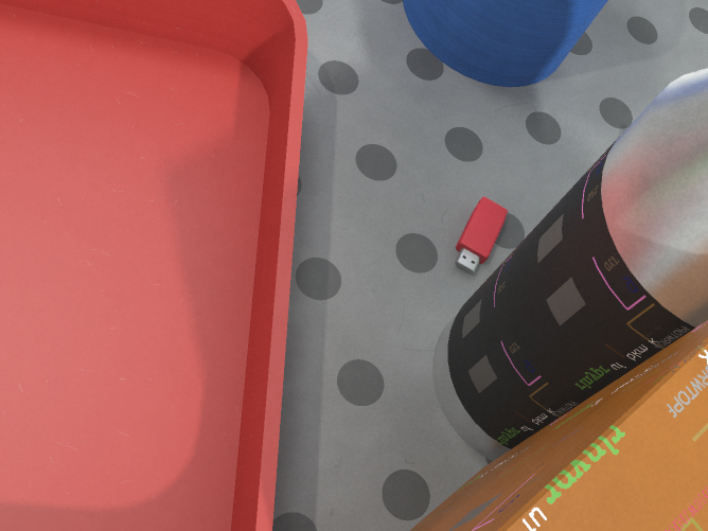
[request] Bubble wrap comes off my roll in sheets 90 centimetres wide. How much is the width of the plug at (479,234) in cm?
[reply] 1.3 cm
